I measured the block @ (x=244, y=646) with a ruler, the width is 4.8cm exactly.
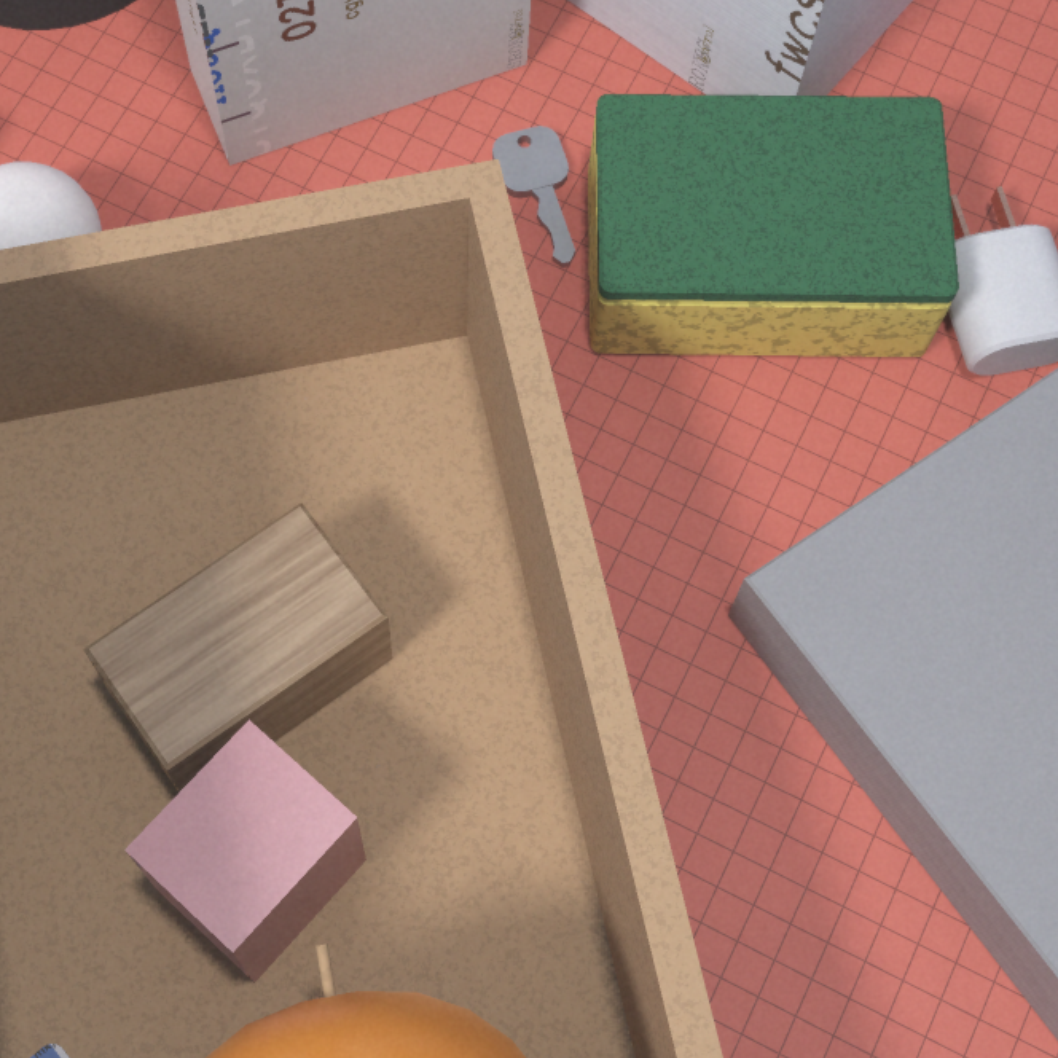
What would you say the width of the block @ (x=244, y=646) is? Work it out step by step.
Physical size = 4.8 cm (given)
No estimate is needed, so the answer is 4.8 cm.
